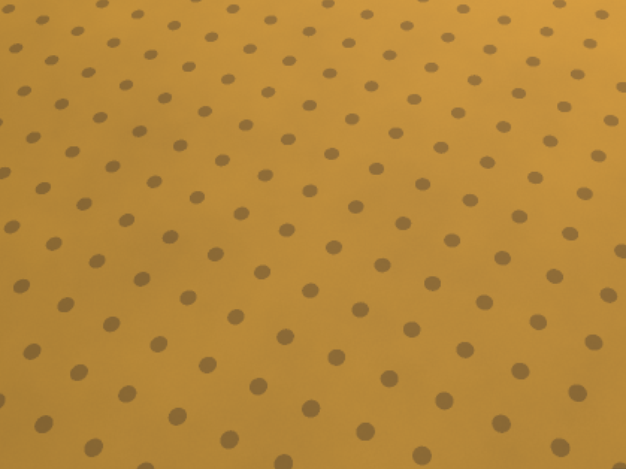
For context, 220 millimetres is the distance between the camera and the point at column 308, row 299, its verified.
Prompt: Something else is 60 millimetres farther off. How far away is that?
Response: 280 millimetres.

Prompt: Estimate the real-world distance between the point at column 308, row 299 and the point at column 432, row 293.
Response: 40 millimetres.

